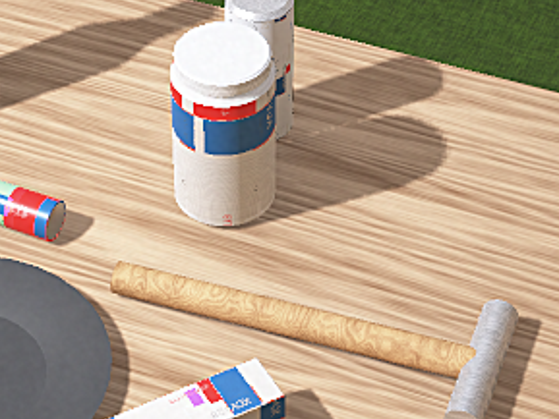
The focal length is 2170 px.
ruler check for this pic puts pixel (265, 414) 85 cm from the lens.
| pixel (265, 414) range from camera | 85 cm |
